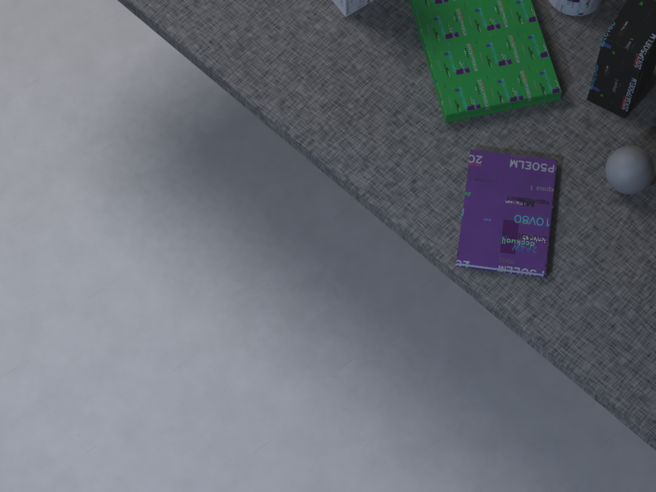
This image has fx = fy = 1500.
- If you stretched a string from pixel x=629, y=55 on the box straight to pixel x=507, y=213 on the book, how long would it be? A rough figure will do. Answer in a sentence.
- The distance is about 0.3 m.
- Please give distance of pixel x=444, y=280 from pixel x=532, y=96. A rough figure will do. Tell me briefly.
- About 0.7 m apart.
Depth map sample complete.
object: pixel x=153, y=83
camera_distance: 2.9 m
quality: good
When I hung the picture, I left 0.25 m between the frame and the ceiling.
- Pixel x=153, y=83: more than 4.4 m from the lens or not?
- No
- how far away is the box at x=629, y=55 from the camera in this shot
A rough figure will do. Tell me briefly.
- 2 m.
